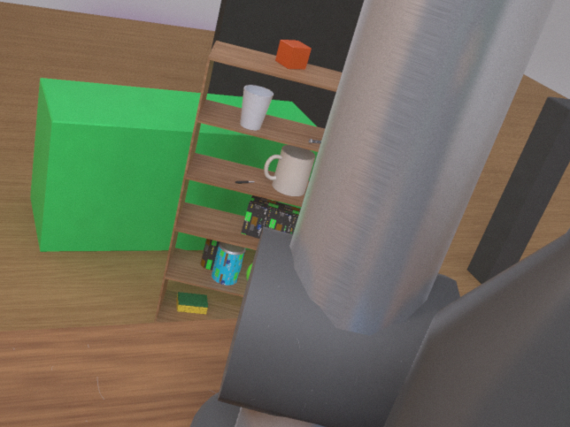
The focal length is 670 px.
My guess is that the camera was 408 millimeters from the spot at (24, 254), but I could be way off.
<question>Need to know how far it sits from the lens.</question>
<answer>approximately 1975 millimeters</answer>
